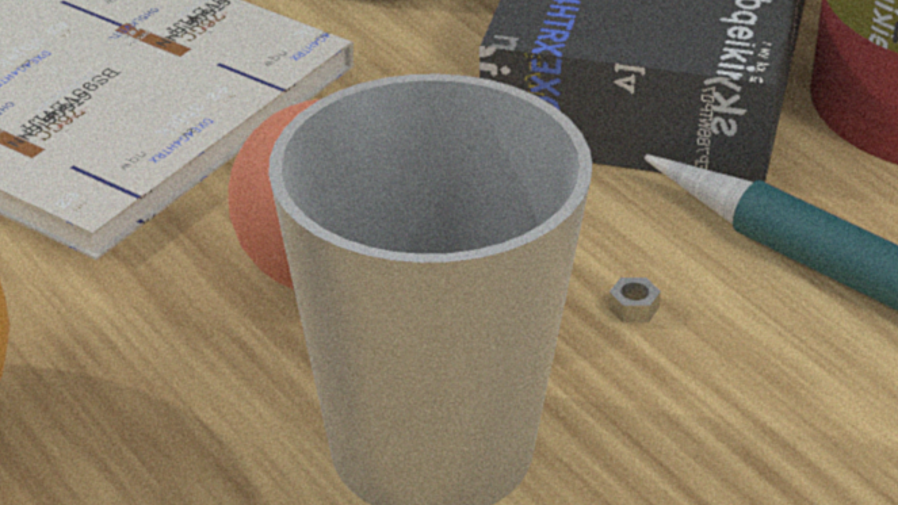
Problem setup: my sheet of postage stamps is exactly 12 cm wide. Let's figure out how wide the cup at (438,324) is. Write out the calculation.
Distance from the camera ~ 49.0 cm
Edges: (289, 265), (559, 321)
Span in pixels = sqrt((559 - 289)**2 + (321 - 265)**2) = 276 px
Focal length ~ 2030 px
Real span = distance from the camera * span in pixels / focal length = 49.0 * 276 / 2030 = 6.7 cm
